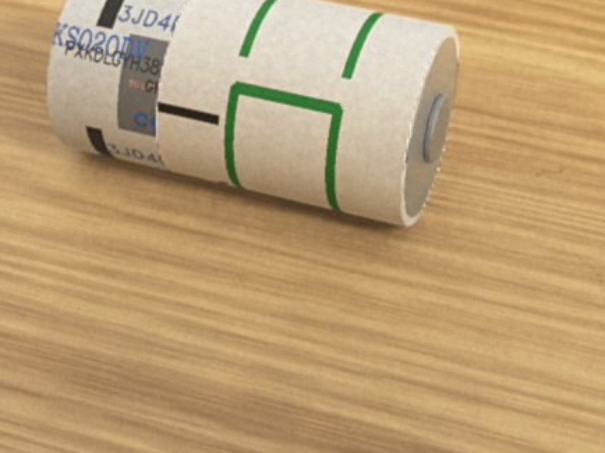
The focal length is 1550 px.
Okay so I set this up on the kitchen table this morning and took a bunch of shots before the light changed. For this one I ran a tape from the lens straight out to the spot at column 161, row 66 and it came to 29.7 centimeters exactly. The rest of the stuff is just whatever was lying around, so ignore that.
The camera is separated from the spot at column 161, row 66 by 29.7 centimeters.
